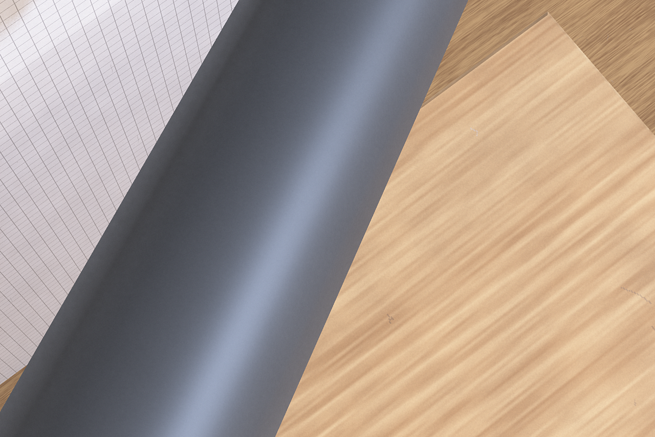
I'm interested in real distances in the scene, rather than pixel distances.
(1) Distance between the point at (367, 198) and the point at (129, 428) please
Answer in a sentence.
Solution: It's about 9 cm.
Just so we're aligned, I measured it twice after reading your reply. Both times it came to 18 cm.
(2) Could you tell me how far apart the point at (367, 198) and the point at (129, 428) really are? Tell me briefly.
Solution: Based on your figure, 18 cm.
